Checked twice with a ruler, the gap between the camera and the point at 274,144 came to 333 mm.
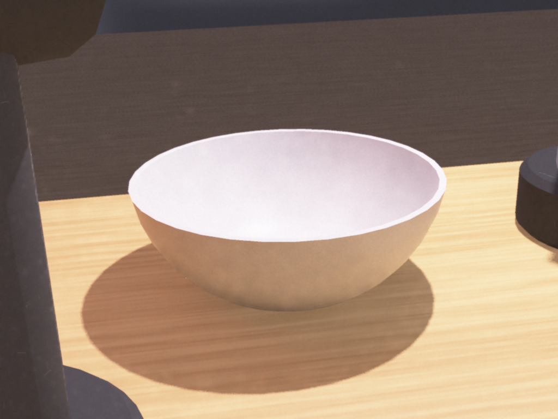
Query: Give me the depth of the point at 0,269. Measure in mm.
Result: 143 mm
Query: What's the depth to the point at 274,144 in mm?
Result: 333 mm
